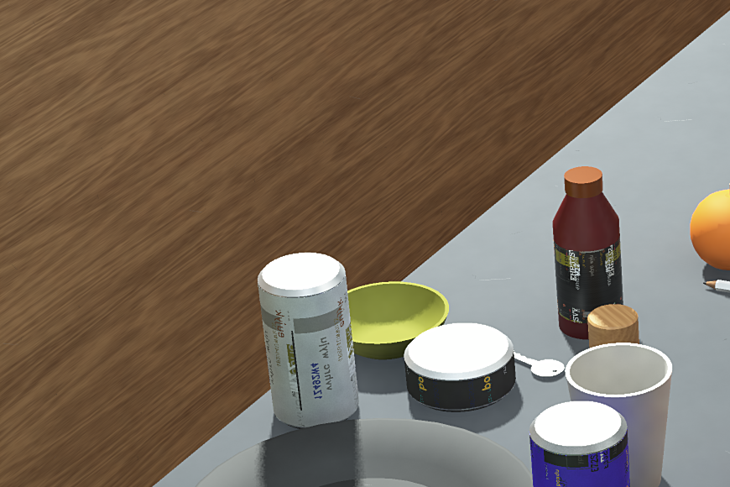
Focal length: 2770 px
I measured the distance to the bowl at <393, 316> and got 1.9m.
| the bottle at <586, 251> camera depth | 1.84m |
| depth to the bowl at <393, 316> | 1.9m |
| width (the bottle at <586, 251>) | 0.04m |
